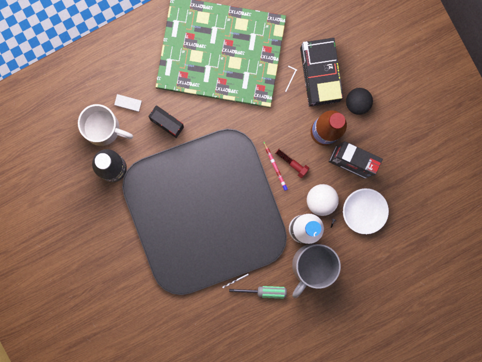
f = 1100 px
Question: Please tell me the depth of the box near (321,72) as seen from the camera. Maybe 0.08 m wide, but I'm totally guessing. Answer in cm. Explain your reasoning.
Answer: True size ≈ 7.3 cm
Edge pixels: (304, 74), (338, 69)
Apparent size = √((338 - 304)² + (74 - 69)²) = 34 px
Distance = focal length · true size / apparent size = 1100 · 7.3 / 34 = 236.2 cm
